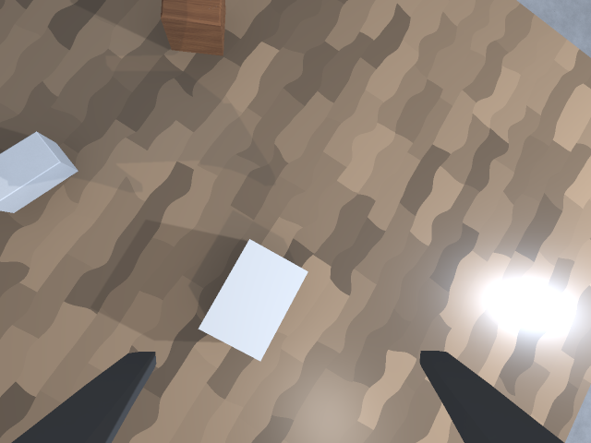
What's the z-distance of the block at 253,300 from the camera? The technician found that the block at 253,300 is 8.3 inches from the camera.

8.3 inches.

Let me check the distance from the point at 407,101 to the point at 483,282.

About 6.4 inches.

